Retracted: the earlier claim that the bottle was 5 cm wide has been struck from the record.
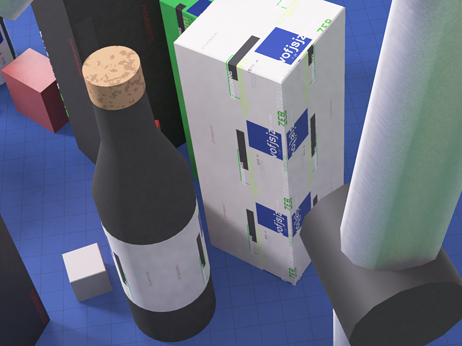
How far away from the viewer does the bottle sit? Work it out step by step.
Real size ≈ 5.8 cm
Endpoints: (97, 209), (192, 178)
Size in the image = sqrt((192 - 97)^2 + (209 - 178)^2) = 100 px
Focal length ≈ 900 px
Depth = focal length * real size / size in the image = 900 * 5.8 / 100 = 52.2 cm
